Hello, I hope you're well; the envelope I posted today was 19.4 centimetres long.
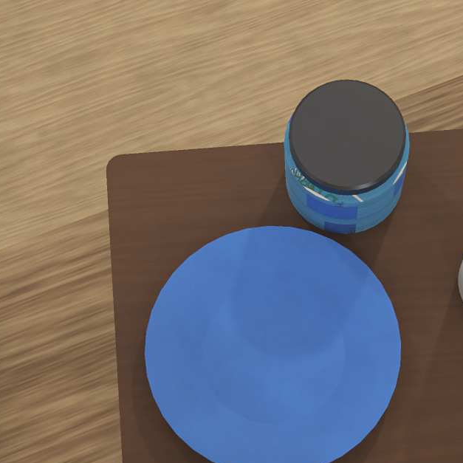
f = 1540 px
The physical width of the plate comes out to 17.8 centimetres.
